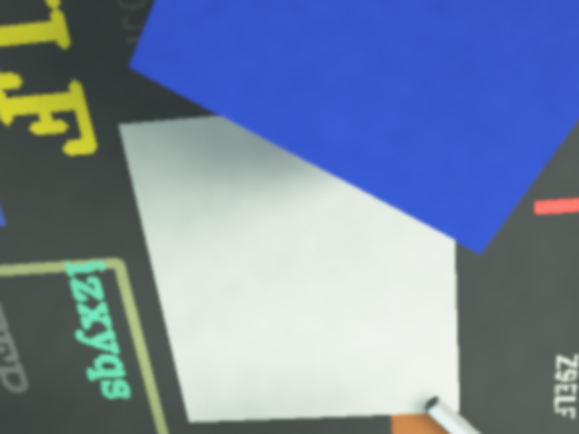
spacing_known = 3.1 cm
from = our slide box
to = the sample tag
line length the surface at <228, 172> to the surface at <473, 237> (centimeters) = 7.2
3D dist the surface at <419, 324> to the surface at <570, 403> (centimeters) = 4.3
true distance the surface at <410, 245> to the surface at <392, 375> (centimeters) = 3.5
